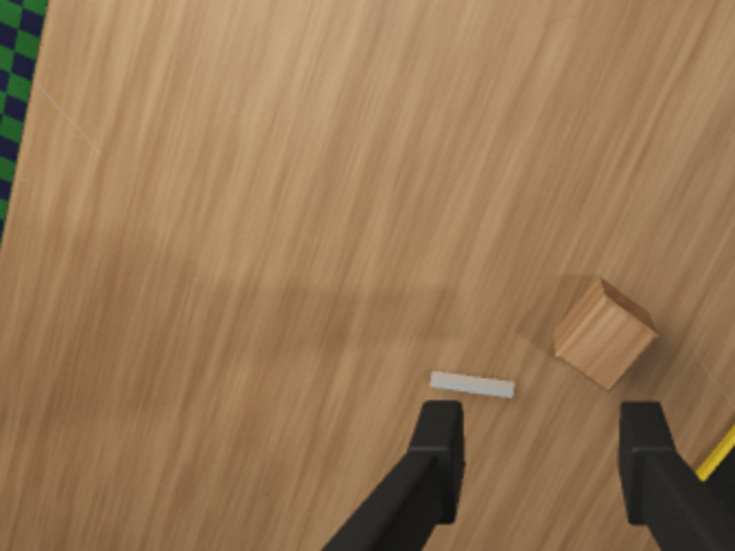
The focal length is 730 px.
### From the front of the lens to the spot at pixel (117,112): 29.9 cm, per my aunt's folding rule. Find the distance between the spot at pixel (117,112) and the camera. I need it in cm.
29.9 cm

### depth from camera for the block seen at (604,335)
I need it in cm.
24.6 cm

